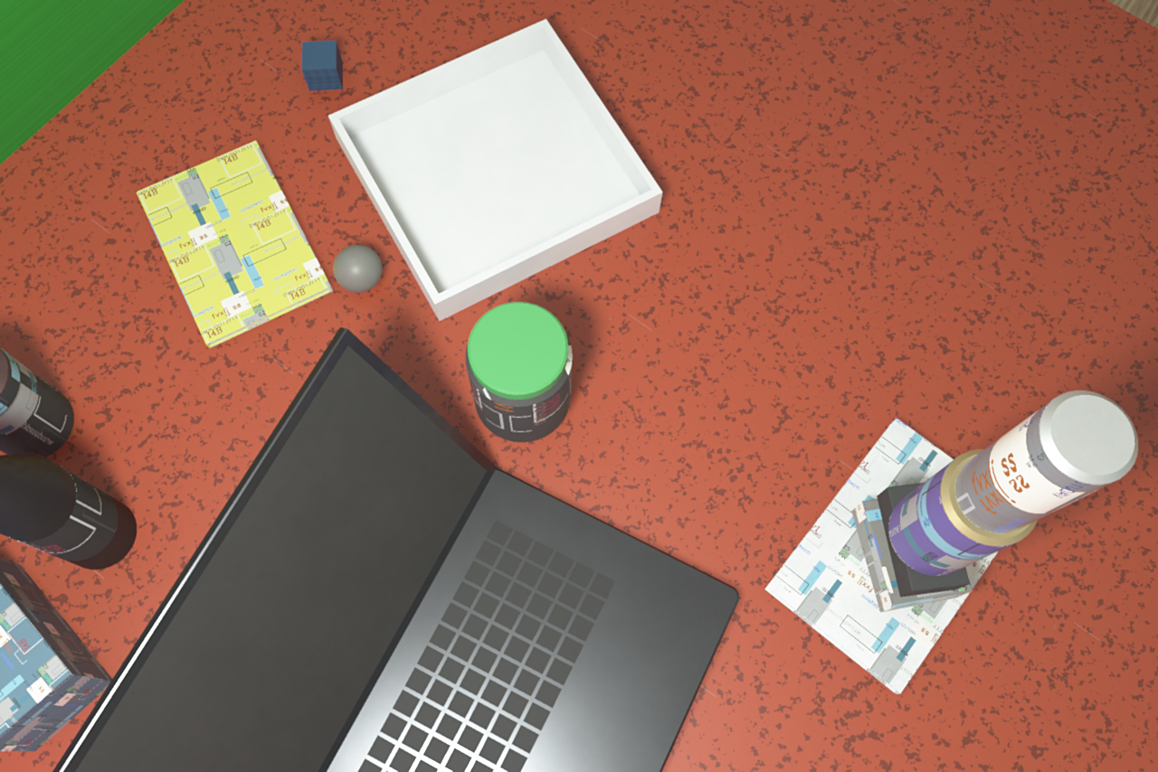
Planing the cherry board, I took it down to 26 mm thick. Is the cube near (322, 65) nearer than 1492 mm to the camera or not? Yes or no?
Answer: yes
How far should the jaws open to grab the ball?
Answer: roughly 42 mm
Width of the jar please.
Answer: 80 mm or so.
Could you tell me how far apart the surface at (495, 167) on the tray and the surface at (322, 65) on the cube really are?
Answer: Approximately 192 mm.
